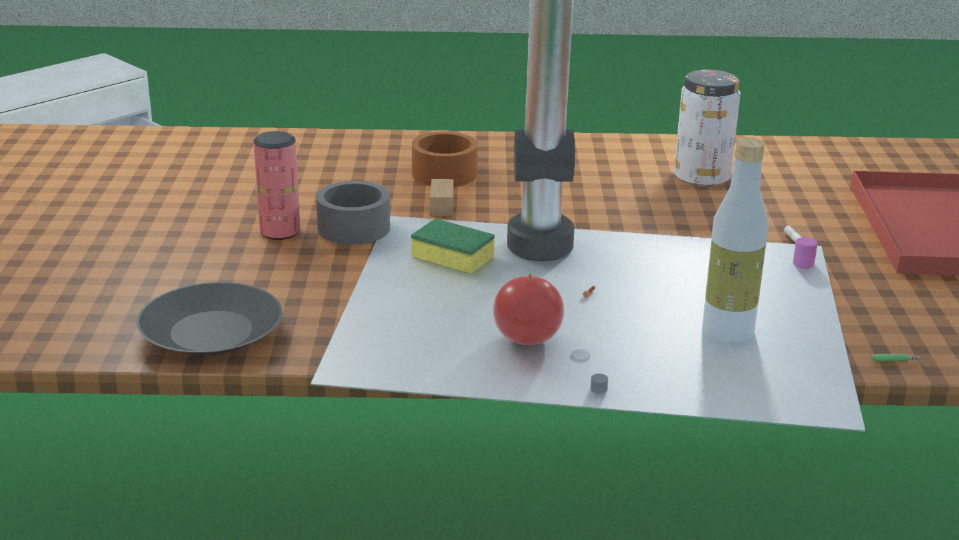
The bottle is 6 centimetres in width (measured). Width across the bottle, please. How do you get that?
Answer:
Real size = 6.0 cm (from the question)
There's nothing to calculate: the width is 6.0 cm.
